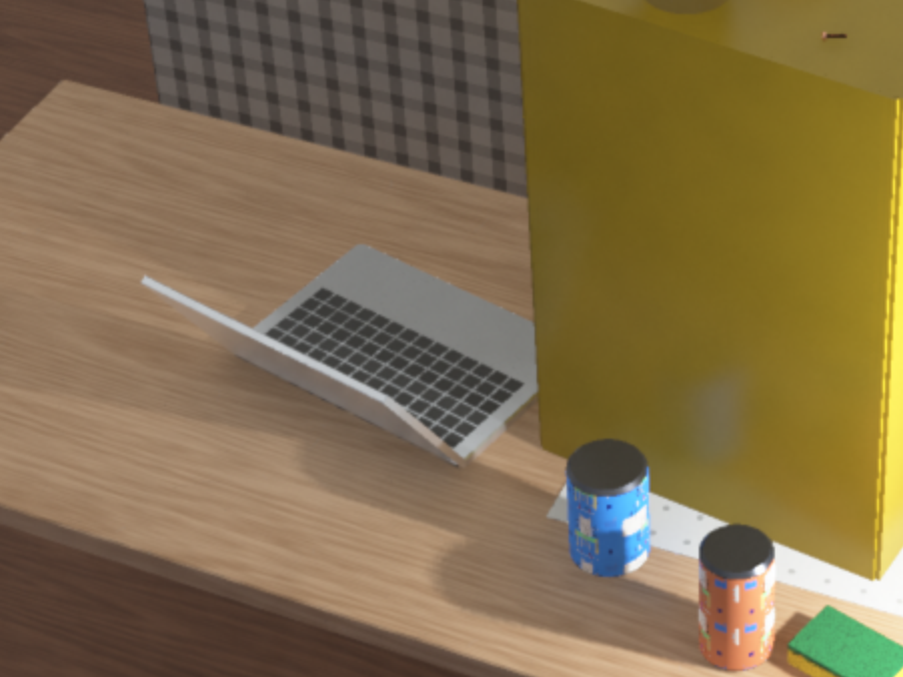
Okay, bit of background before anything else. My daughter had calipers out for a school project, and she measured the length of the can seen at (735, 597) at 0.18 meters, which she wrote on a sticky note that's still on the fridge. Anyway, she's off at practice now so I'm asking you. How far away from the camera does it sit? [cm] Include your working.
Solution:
Actual span = 18.0 cm (as stated)
Opposite edges: (736, 525), (736, 669)
Span in pixels = 669 - 525 = 144 px
Focal length ≈ 2650 px
Distance from the camera = focal length * actual span / span in pixels = 2650 * 18.0 / 144 = 331.2 cm
